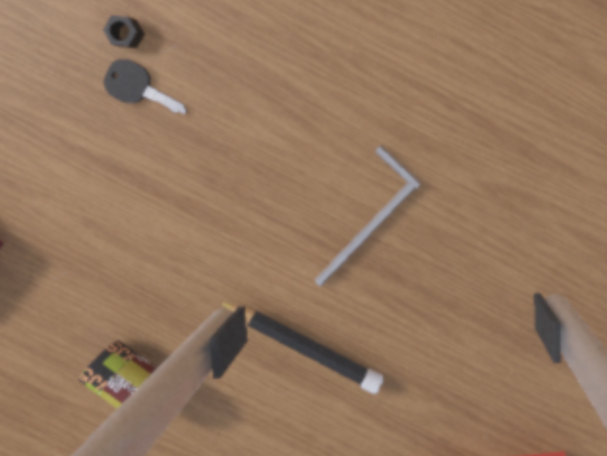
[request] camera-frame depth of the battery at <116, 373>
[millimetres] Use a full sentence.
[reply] The battery at <116, 373> is at a depth of 308 mm.
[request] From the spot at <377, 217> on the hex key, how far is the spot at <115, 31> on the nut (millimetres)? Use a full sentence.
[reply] A straight line from the spot at <377, 217> on the hex key to the spot at <115, 31> on the nut would be 180 mm long.
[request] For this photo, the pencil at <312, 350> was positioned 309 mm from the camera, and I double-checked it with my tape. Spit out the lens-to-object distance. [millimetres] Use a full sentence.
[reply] The camera sees the pencil at <312, 350> at a depth of 309 mm.
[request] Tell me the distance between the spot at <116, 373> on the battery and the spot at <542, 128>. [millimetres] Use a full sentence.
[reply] A string stretched from the spot at <116, 373> on the battery to the spot at <542, 128> would measure 295 mm.
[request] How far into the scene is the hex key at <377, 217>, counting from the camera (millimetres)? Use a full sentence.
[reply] Relative to the camera, the hex key at <377, 217> sits at a depth of 283 mm.
